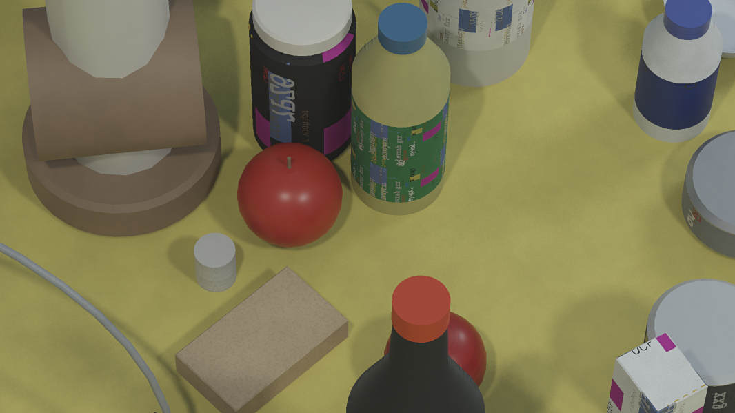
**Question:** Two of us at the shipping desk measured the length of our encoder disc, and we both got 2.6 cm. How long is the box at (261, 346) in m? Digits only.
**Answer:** 0.1

